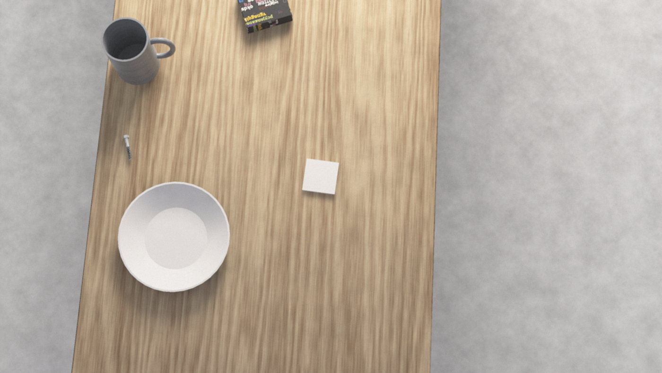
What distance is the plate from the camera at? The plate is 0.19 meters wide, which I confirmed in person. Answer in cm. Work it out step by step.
Actual size = 19.0 cm (from the question)
Edge pixels: (123, 262), (224, 211)
Apparent size = √((224 − 123)² + (262 − 211)²) = 113 px
Focal length ≈ 940 px
Distance from the camera = focal length × actual size ÷ apparent size = 940 × 19.0 ÷ 113 = 158.1 cm
